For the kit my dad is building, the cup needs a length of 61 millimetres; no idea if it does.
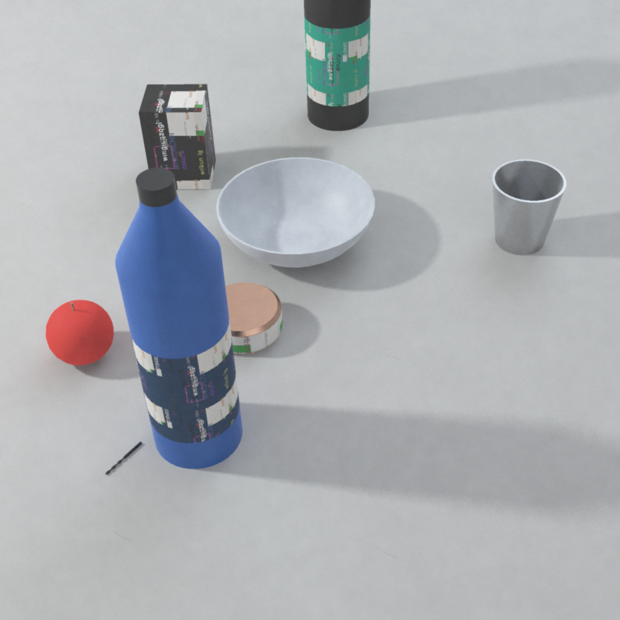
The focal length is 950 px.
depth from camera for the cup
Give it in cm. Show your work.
Real size ≈ 11.2 cm
Edges: (529, 159), (529, 254)
Size in the image = 254 - 159 = 95 px
Distance from the camera = focal length * real size / size in the image = 950 * 11.2 / 95 = 112.0 cm
